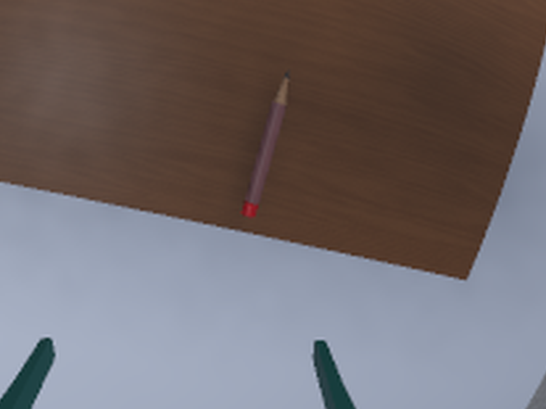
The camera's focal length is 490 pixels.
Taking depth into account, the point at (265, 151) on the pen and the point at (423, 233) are 0.145 meters apart.
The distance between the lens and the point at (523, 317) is 0.421 meters.
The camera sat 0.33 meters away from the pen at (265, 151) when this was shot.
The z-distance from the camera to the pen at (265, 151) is 0.33 meters.
